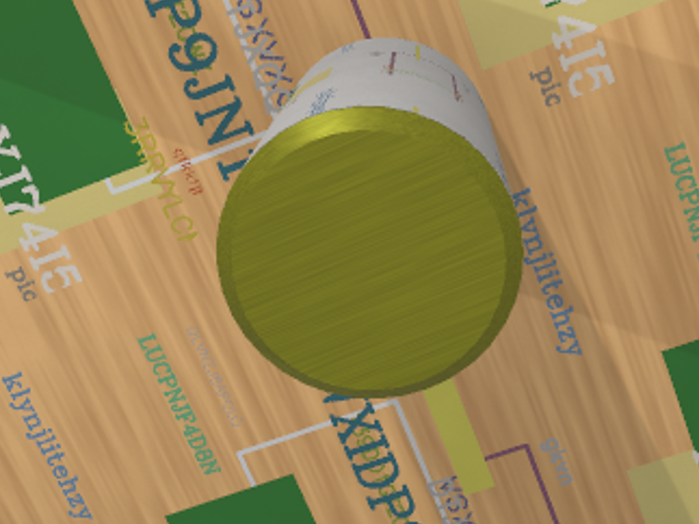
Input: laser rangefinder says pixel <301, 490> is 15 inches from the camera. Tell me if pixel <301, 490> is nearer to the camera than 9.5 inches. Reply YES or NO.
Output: NO.
